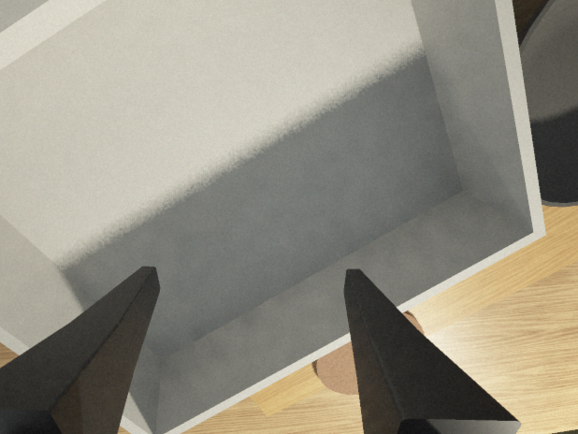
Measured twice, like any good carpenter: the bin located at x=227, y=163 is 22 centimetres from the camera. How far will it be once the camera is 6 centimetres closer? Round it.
16 centimetres

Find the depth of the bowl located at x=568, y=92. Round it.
25 centimetres

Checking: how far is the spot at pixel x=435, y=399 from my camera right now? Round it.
7 centimetres

